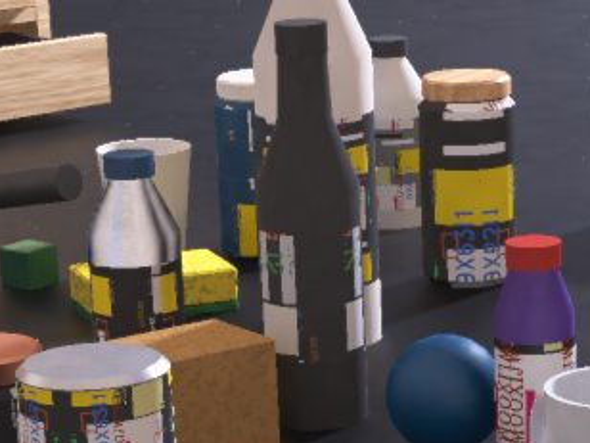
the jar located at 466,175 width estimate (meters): 0.07
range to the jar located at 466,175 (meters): 1.77
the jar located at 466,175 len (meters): 0.15
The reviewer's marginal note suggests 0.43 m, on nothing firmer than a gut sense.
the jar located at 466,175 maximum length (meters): 0.15
